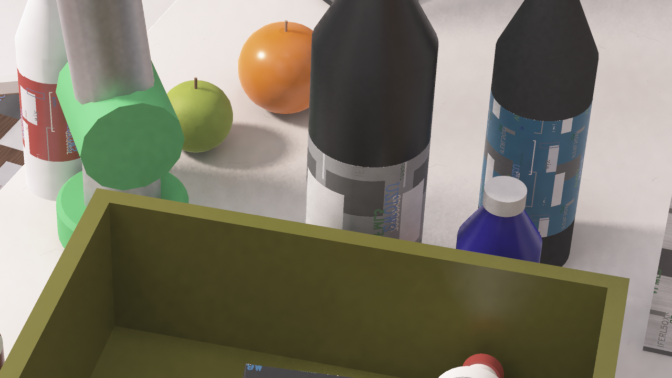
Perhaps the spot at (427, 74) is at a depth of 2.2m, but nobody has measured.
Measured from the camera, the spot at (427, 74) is 1.3m away.
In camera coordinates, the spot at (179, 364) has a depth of 1.4m.
